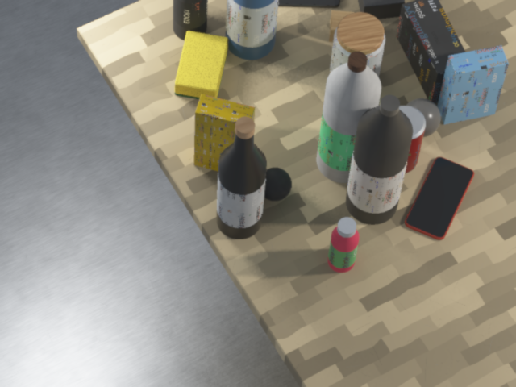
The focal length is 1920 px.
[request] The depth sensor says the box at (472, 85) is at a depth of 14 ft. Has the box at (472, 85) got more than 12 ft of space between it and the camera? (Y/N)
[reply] Y
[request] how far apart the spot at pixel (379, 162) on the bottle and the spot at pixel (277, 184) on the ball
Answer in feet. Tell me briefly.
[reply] Straight line: 1 ft.
